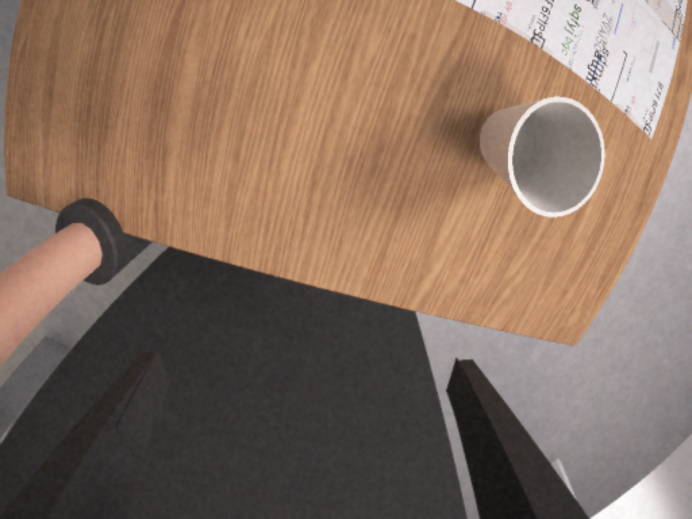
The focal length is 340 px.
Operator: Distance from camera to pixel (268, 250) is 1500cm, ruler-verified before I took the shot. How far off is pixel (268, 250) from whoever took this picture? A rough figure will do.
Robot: It looks closer to 29cm, so I'd double-check that 1500cm.
